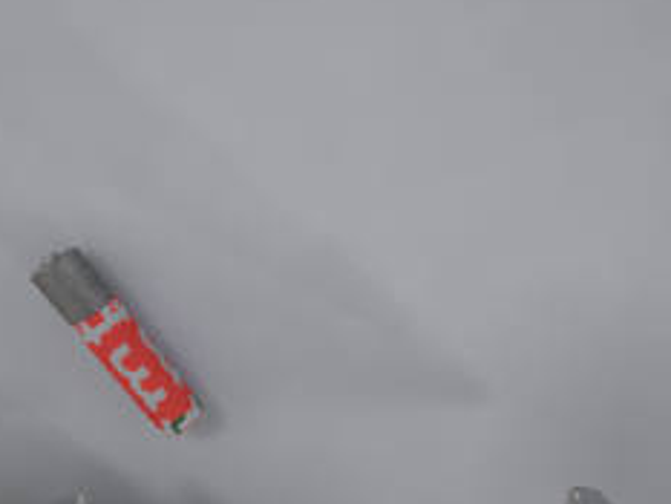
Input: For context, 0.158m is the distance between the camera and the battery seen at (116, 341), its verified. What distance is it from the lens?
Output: 0.158m.
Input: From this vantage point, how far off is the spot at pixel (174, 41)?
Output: About 0.144m.
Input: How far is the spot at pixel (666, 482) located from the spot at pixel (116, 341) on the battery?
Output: About 0.179m.
